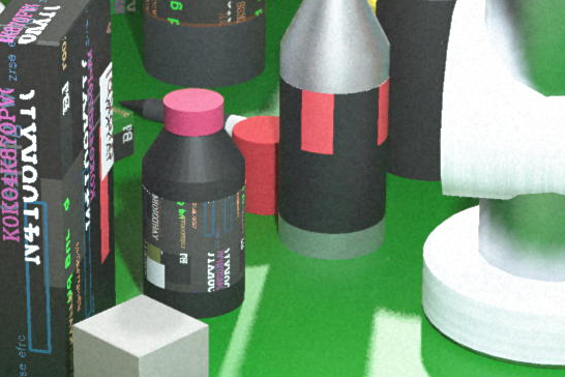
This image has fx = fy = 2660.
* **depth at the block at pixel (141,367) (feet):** 4
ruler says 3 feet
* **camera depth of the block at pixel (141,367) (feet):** 3
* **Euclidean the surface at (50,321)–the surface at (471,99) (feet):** 0.6
